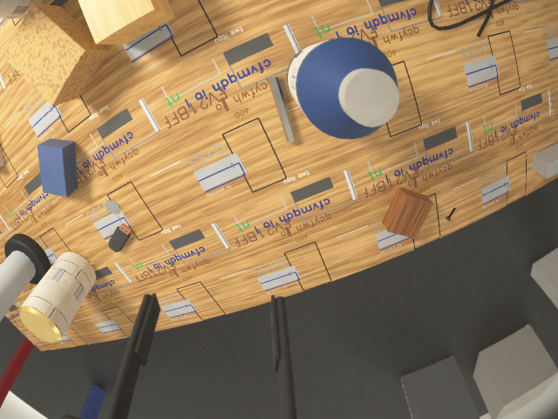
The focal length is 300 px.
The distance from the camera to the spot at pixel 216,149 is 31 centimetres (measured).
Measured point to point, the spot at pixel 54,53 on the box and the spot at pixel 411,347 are 209.5 centimetres apart.
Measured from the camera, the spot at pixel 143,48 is 25.2 centimetres away.
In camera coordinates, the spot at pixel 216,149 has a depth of 31 centimetres.
